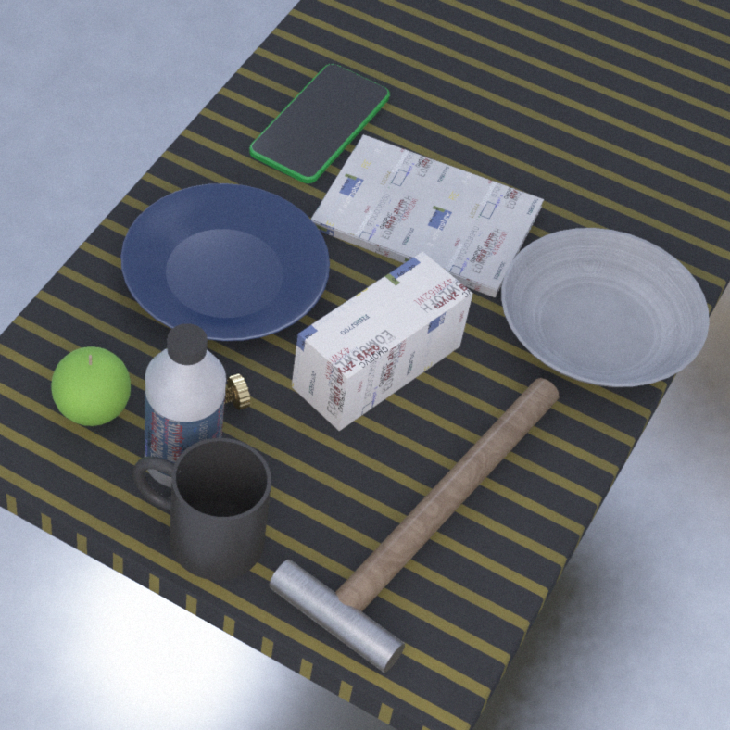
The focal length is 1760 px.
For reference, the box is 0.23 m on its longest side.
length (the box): 0.23 m.
